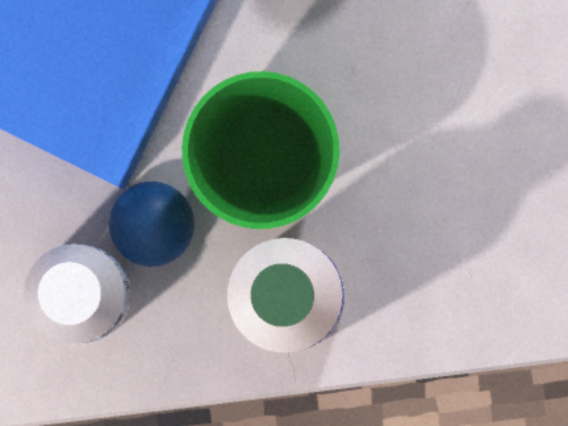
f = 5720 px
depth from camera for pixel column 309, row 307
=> 270 centimetres
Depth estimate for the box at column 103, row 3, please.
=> 281 centimetres
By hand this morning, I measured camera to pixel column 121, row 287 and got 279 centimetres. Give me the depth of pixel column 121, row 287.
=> 279 centimetres
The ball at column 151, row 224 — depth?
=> 283 centimetres
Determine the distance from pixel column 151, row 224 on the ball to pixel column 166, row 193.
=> 2 centimetres
